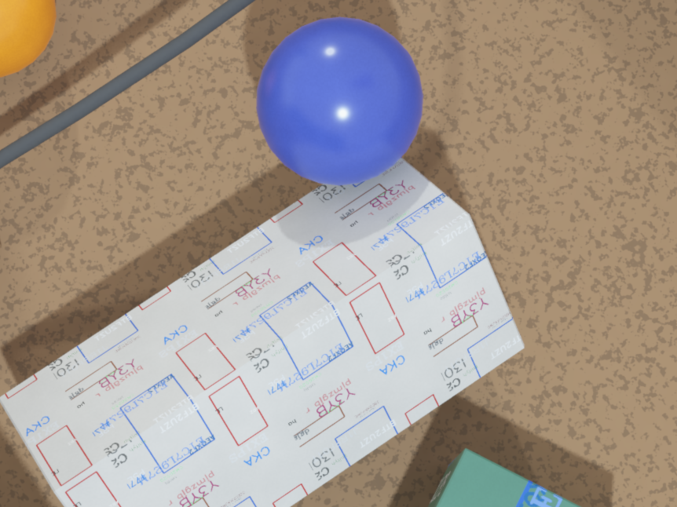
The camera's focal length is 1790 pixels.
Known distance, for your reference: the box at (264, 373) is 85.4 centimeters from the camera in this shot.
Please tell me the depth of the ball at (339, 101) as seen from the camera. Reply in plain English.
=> It's 85.1 centimeters away.
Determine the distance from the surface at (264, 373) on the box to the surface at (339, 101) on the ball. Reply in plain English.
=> I get 13.5 centimeters.
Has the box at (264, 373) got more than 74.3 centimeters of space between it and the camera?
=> yes
